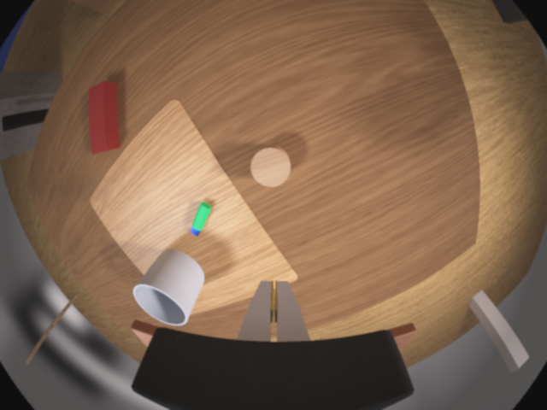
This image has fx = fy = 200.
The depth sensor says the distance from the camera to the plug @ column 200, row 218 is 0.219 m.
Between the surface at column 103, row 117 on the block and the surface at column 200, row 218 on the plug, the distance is 0.181 m.
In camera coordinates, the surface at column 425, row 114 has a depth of 0.168 m.
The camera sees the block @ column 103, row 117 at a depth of 0.156 m.
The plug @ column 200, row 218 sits 0.219 m from the camera.
